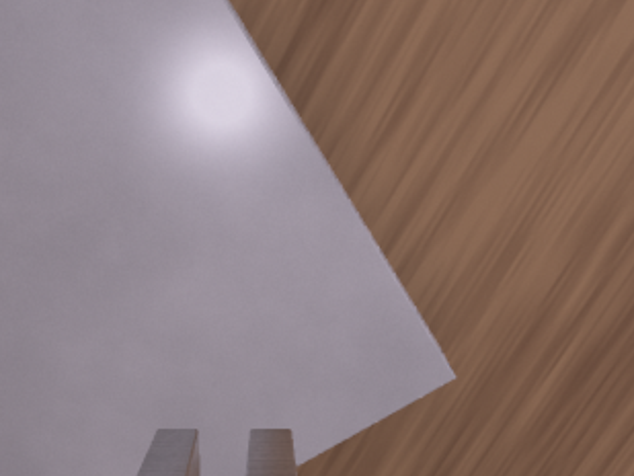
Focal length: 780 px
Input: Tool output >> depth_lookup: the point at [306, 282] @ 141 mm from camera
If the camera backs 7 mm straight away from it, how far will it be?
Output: 148 mm
